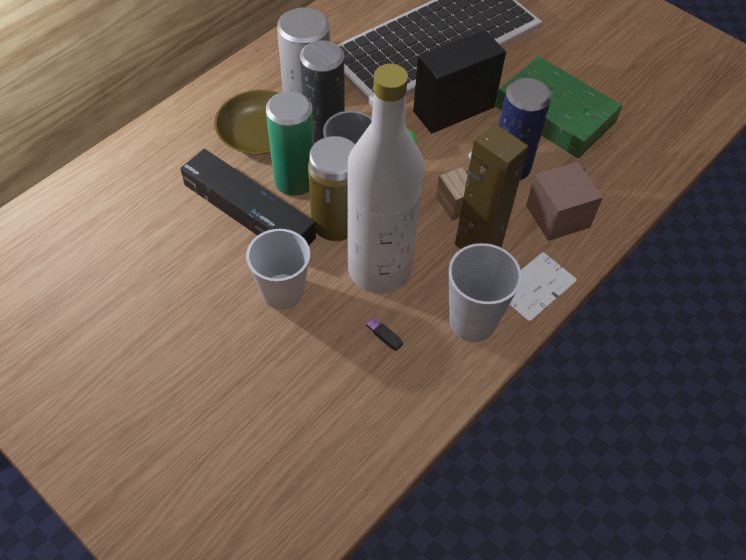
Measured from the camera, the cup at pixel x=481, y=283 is 92 cm away.
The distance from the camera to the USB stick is 92 cm.
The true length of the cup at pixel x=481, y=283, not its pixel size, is 11 cm.
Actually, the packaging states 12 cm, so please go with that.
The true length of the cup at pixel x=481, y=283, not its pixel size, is 12 cm.
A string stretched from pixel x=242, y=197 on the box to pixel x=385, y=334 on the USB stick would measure 27 cm.
